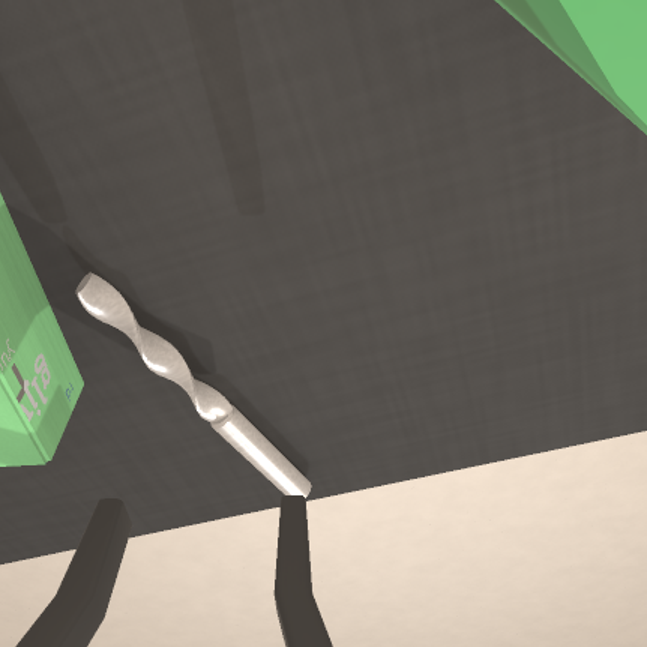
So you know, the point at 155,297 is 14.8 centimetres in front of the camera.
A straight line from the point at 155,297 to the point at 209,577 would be 159.7 centimetres long.
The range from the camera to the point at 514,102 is 12 centimetres.
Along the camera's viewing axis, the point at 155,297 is 14.8 centimetres out.
